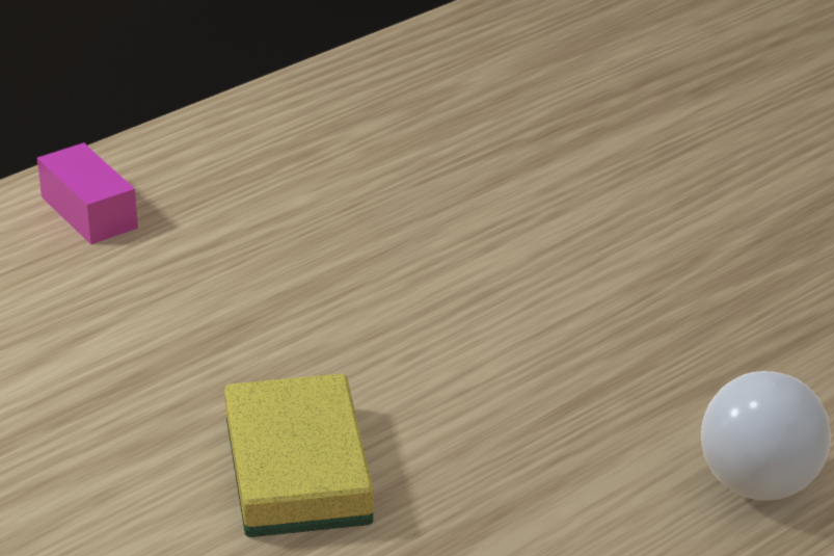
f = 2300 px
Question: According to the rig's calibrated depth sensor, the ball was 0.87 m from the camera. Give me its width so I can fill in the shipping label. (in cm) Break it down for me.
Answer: Distance from the camera = 87.0 cm (your figure)
Edge pixels: (701, 435), (830, 435)
Size in the image = 830 - 701 = 129 px
True size = distance from the camera × size in the image / focal length = 87.0 × 129 / 2300 = 4.9 cm
